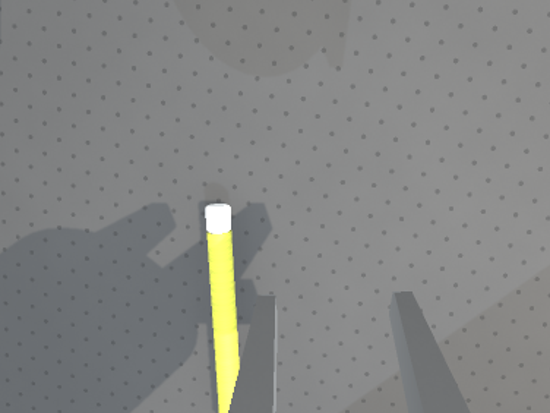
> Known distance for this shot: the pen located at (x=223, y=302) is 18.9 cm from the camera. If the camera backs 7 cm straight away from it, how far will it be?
25.9 cm
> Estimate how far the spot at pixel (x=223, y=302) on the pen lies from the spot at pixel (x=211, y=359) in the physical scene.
about 3.3 cm
